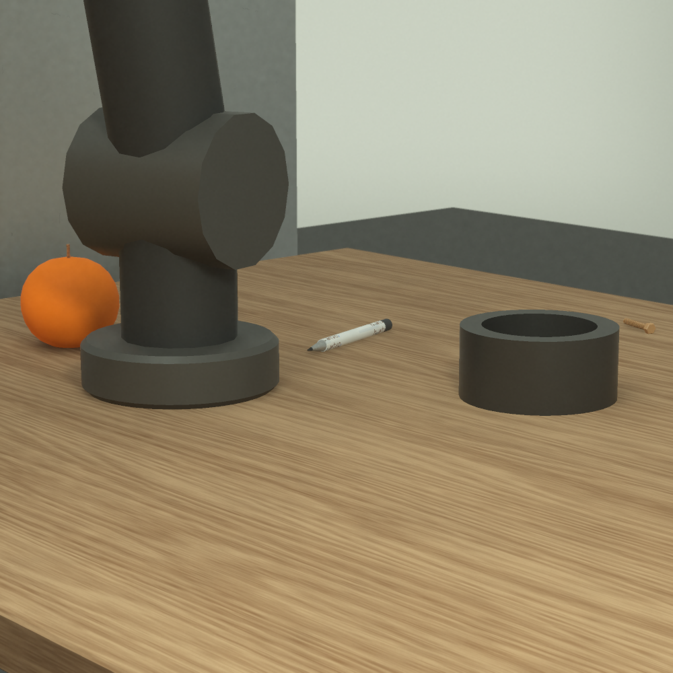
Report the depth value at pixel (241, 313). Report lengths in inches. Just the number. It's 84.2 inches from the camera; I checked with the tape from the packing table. 84.2
